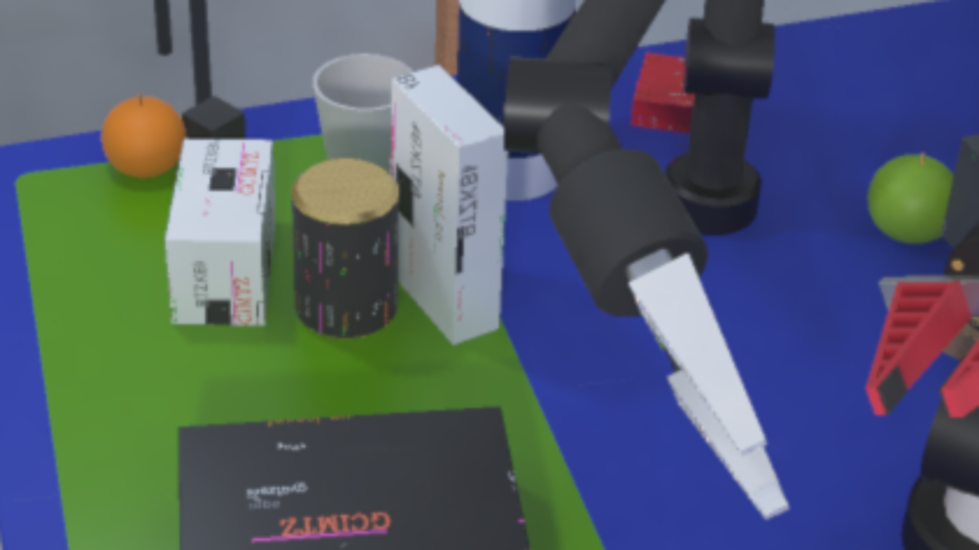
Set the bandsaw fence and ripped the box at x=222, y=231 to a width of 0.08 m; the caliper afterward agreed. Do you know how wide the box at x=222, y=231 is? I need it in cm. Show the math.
True size ≈ 8.0 cm, as given
No estimate is needed, so the answer is 8.0 cm.
